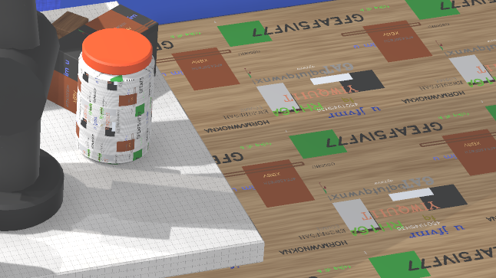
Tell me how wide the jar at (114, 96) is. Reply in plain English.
Just about 0.08 m.
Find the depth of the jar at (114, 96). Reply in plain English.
The depth is 3.58 m.
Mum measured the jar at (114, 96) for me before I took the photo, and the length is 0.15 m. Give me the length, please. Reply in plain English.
Based on your figure, 0.15 m.
